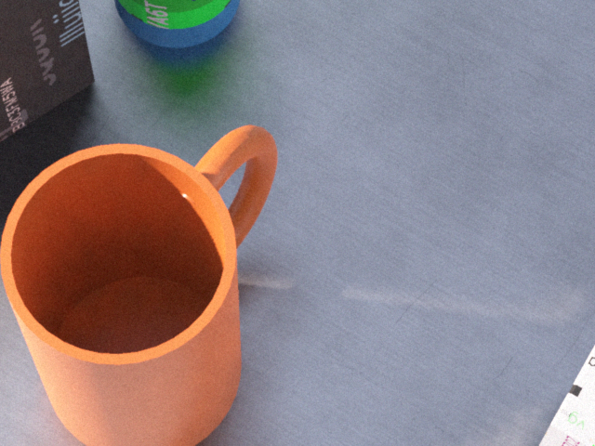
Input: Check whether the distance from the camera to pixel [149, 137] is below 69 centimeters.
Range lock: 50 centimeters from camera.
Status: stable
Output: Yep
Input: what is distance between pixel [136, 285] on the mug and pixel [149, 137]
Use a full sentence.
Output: The direct distance between pixel [136, 285] on the mug and pixel [149, 137] works out to 4.4 centimeters.
